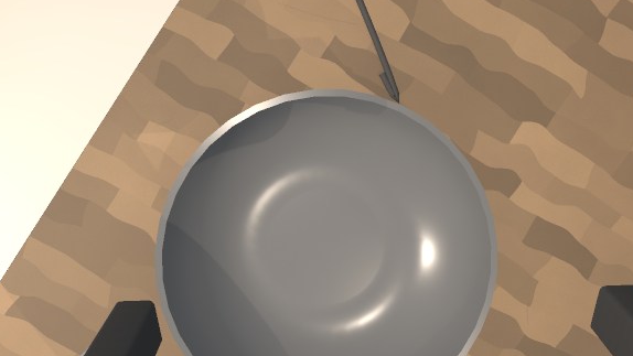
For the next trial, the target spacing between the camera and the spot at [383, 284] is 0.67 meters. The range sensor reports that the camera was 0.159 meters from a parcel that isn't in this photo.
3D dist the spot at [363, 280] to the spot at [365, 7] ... 0.138 meters
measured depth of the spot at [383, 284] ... 0.238 meters
